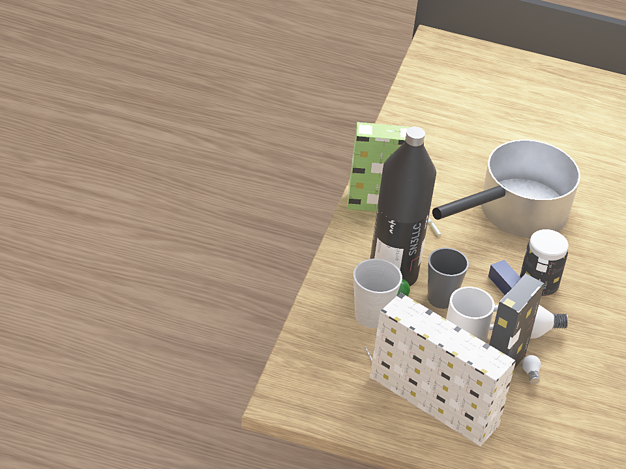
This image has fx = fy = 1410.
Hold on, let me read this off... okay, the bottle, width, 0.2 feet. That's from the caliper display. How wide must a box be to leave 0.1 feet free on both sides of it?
0.4 feet
